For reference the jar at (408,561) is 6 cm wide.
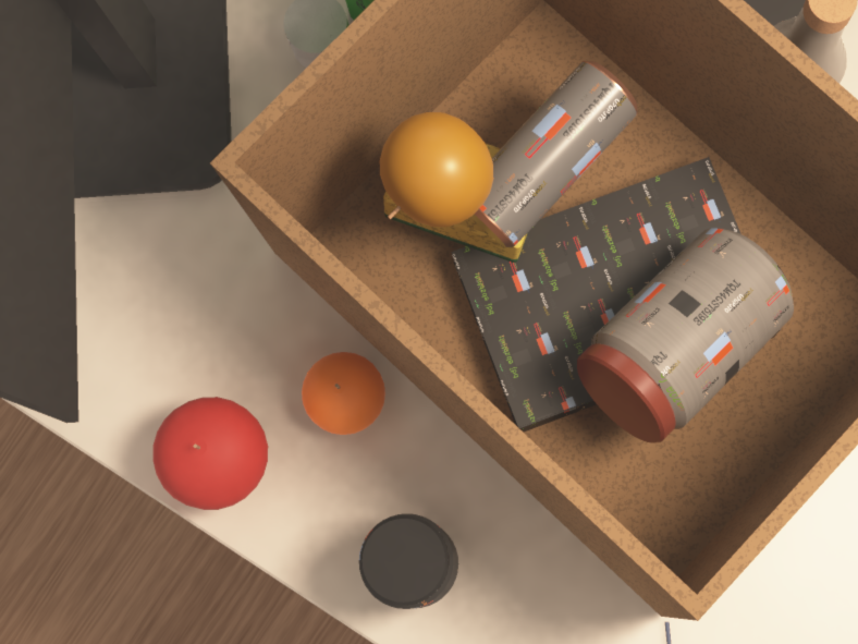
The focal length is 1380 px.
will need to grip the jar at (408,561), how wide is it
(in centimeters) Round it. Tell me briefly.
From what you told me, 6 cm.
